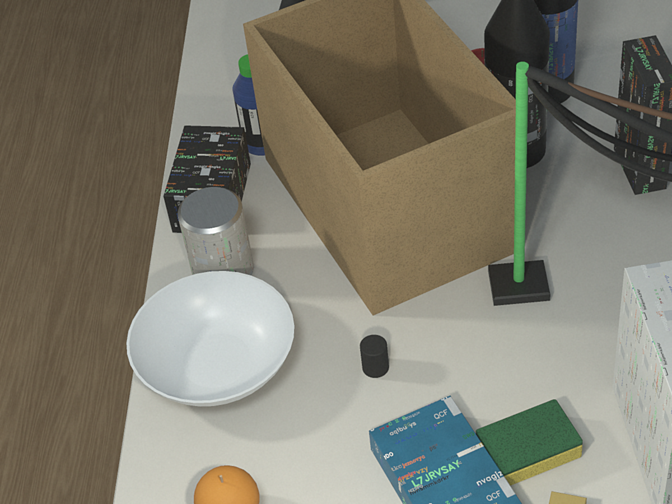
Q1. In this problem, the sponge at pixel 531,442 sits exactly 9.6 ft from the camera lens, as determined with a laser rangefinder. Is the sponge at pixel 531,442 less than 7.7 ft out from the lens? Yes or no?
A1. No

